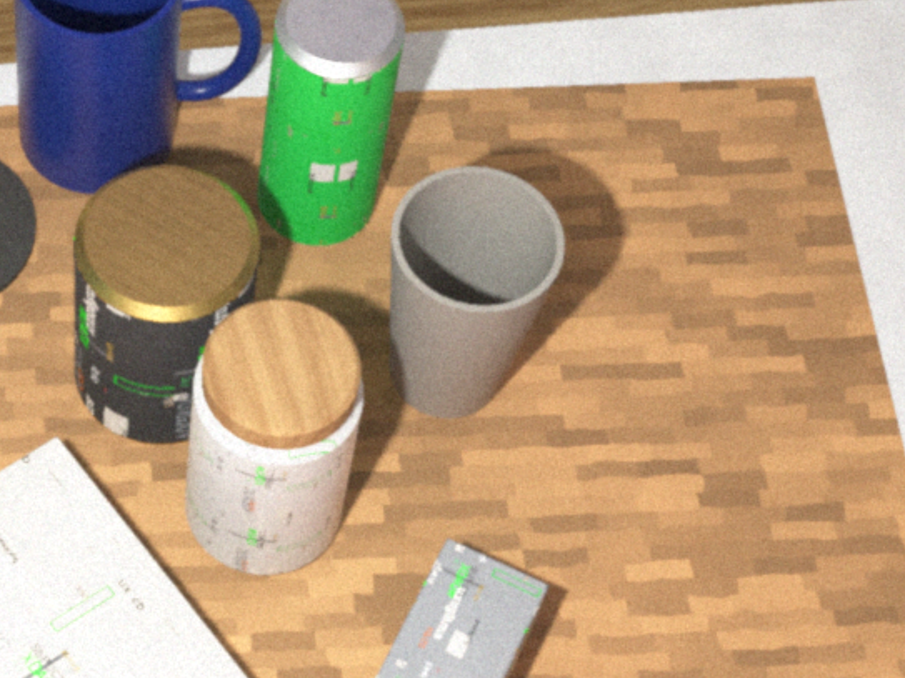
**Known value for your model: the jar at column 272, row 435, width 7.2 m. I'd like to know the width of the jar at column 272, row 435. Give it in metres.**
That 7.2 m doesn't fit this picture. I'd estimate 0.063 m.

